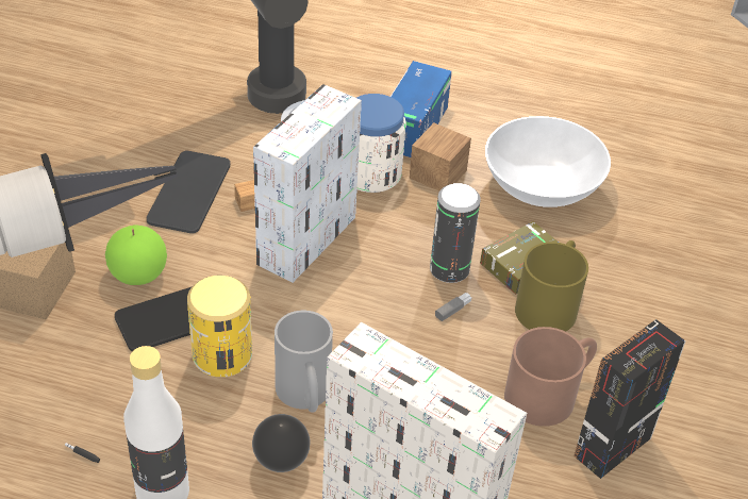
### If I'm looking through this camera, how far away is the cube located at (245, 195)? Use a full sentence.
The cube located at (245, 195) sits 5.5 feet from the camera.

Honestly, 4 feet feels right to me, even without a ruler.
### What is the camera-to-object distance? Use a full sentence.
The cube located at (245, 195) has a depth from the camera of 5.5 feet.

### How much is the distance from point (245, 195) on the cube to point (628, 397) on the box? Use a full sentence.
A string stretched from point (245, 195) on the cube to point (628, 397) on the box would measure 2 feet.

